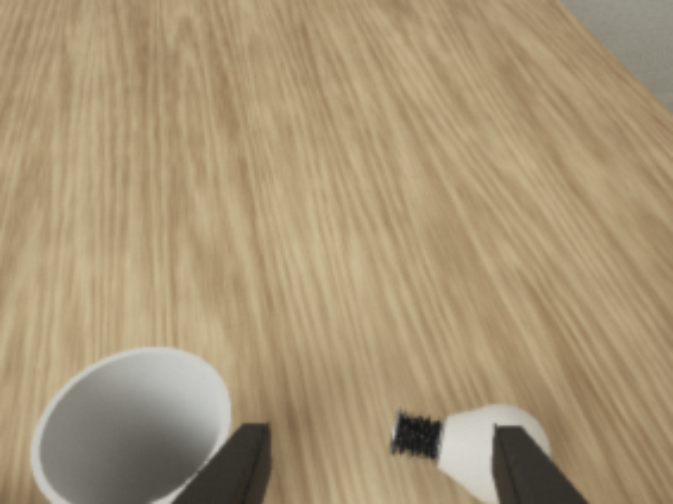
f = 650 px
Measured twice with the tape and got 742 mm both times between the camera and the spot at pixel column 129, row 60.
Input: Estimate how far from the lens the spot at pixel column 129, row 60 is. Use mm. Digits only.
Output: 742
